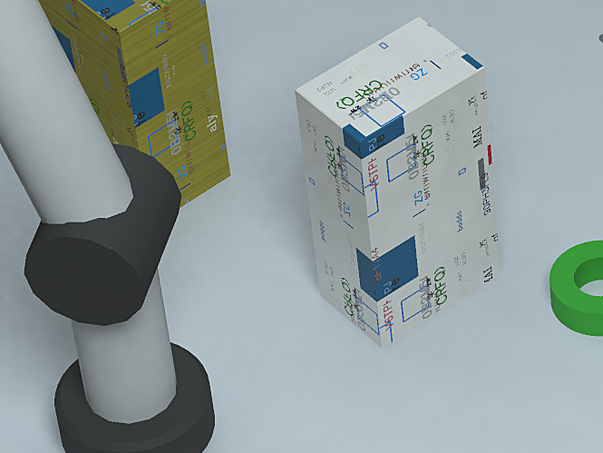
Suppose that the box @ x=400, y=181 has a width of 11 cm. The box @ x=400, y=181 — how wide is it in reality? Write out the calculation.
Actual size ≈ 11.0 cm (given)
No estimate is needed, so the answer is 11.0 cm.
